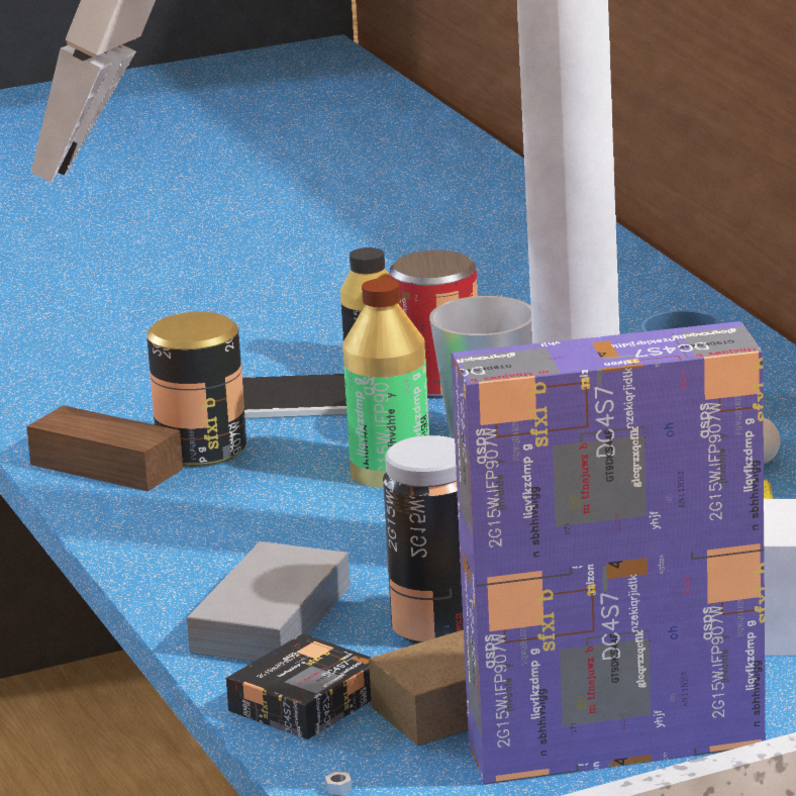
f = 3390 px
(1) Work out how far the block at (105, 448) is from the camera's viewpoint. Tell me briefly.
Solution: Somewhere near 8.9 ft.
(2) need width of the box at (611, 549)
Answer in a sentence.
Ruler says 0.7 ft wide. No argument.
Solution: The answer is 0.7 ft.
